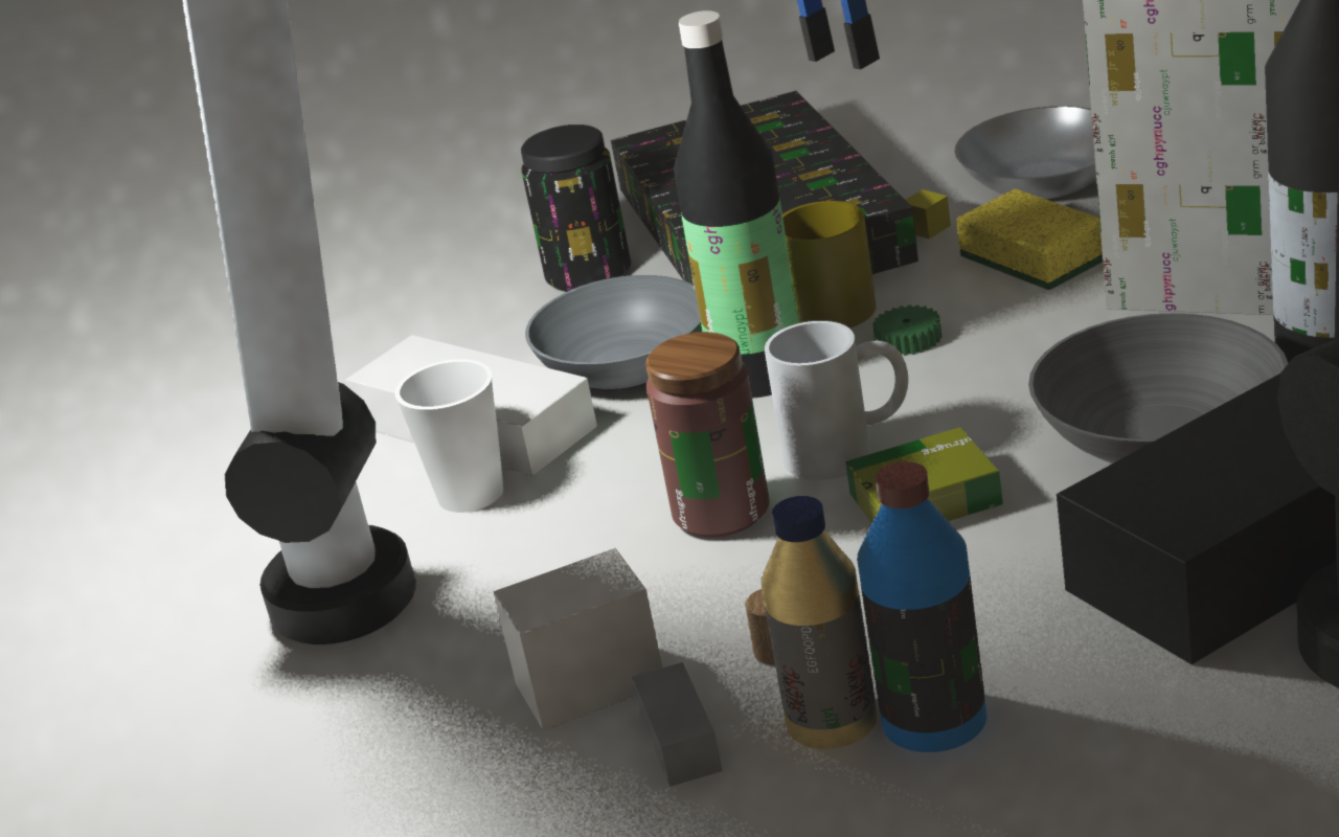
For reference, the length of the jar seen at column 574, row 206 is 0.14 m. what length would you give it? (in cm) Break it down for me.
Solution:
Physical size ≈ 14.0 cm (your figure)
No estimate is needed, so the answer is 14.0 cm.
